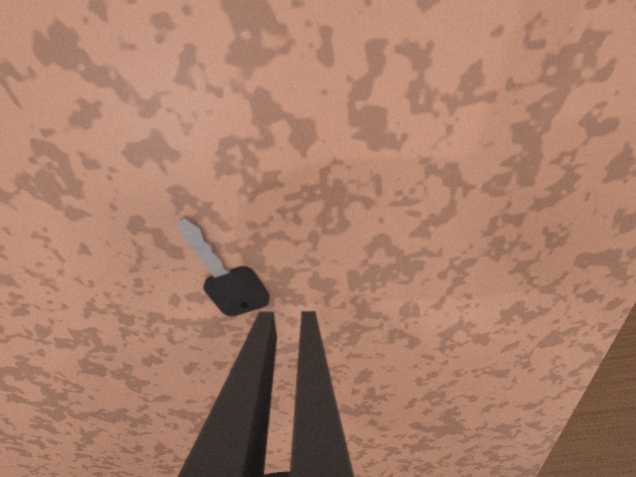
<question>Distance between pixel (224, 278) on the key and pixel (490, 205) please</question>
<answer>about 116 mm</answer>
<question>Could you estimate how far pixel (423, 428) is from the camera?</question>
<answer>about 234 mm</answer>
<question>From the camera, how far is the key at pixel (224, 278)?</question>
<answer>about 144 mm</answer>
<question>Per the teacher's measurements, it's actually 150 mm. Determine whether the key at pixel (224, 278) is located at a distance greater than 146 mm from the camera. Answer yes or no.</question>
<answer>yes</answer>
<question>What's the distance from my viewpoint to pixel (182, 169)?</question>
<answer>about 123 mm</answer>
